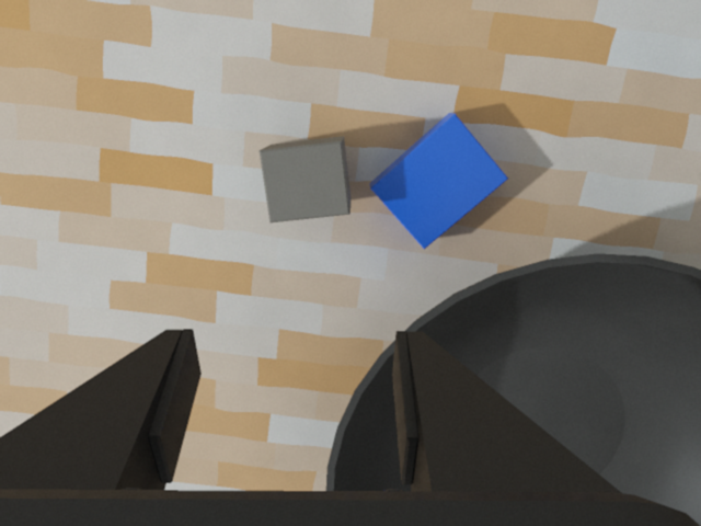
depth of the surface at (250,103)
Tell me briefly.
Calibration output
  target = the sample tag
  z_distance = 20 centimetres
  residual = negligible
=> 25 centimetres, roughly.
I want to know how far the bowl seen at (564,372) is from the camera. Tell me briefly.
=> Around 27 centimetres.
